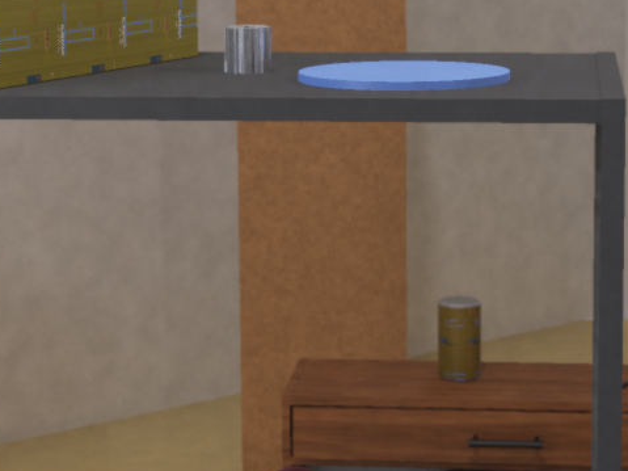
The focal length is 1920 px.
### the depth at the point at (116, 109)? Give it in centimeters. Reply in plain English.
The range from the camera to the point at (116, 109) is 84.4 centimetres.

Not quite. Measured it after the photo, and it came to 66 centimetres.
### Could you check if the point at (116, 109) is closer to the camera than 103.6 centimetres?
yes

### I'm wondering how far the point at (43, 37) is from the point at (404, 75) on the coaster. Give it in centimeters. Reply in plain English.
A string stretched from the point at (404, 75) on the coaster to the point at (43, 37) would measure 13.4 centimetres.

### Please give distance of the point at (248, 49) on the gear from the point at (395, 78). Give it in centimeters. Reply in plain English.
The point at (248, 49) on the gear and the point at (395, 78) are 7.4 centimetres apart.

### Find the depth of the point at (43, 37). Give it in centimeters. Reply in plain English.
Relative to the camera, the point at (43, 37) sits at a depth of 70.6 centimetres.

